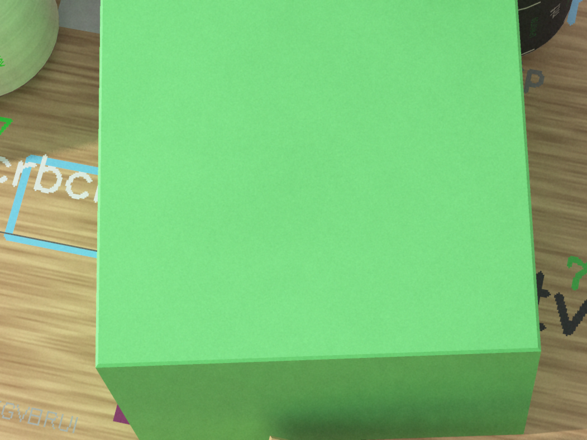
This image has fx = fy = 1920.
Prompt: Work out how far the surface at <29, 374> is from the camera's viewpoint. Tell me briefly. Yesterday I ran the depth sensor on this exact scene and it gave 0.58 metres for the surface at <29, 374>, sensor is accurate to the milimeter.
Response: According to the information above, 0.58 metres.

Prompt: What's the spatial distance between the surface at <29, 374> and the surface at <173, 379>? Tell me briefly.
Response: Straight line: 0.095 metres.

